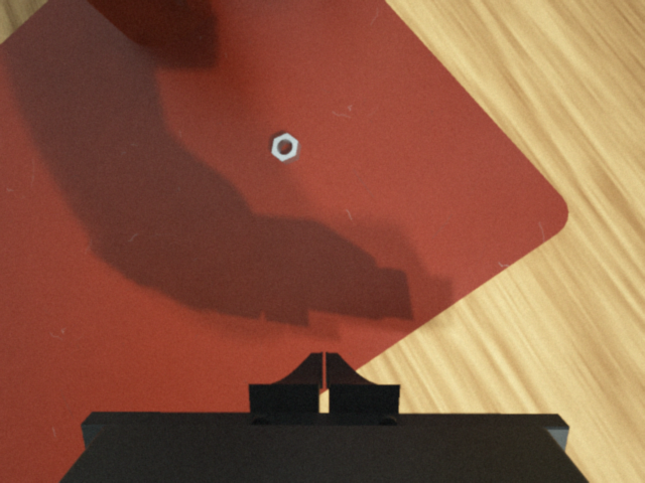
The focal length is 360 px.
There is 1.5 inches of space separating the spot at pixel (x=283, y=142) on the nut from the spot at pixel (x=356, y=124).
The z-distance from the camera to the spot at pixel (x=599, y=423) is 5.9 inches.
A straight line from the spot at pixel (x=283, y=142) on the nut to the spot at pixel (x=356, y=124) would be 1.5 inches long.
